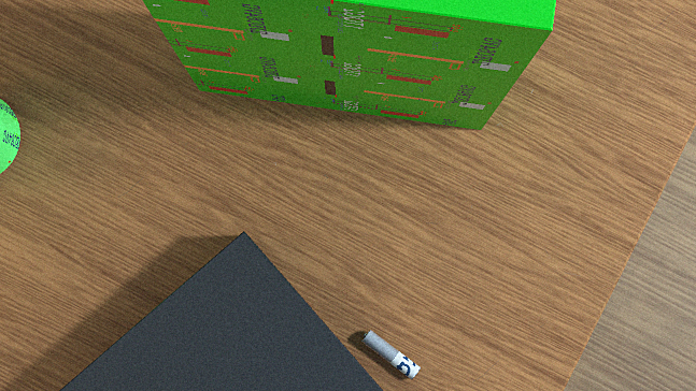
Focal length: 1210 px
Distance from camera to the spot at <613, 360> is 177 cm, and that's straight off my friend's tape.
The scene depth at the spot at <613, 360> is 177 cm.
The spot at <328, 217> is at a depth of 97 cm.
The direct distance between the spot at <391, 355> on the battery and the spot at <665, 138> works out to 28 cm.
